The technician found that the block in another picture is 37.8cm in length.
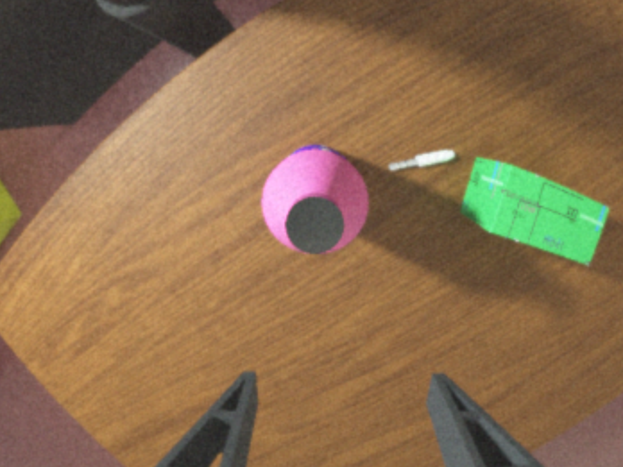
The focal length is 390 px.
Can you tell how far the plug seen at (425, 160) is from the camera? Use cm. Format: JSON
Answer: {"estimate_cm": 37.7}
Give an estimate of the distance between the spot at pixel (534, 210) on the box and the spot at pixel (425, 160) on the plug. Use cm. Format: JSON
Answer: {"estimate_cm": 11.8}
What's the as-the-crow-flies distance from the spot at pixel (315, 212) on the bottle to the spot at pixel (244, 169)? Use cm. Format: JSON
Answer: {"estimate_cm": 21.6}
